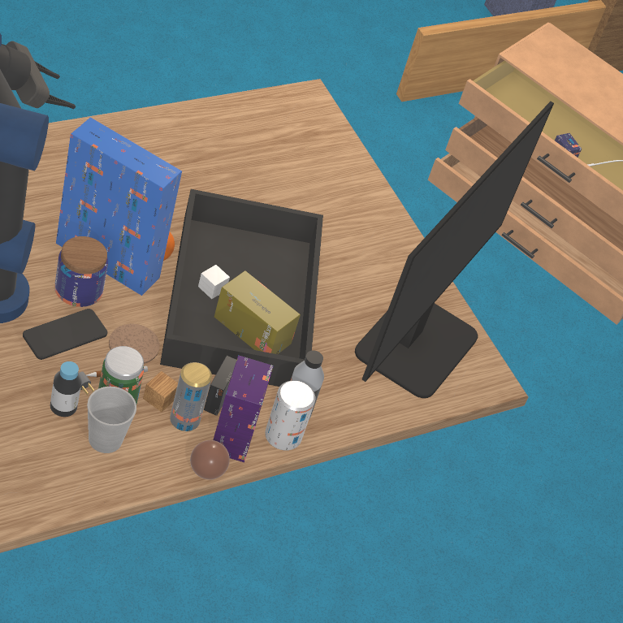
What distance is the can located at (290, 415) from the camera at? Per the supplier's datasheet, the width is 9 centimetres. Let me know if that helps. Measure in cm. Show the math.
Real size = 9.0 cm (given)
Edges: (272, 409), (308, 421)
Apparent size = sqrt((308 - 272)^2 + (421 - 409)^2) = 38 px
Focal length ≈ 1610 px
Depth = focal length * real size / apparent size = 1610 * 9.0 / 38 = 381.3 cm
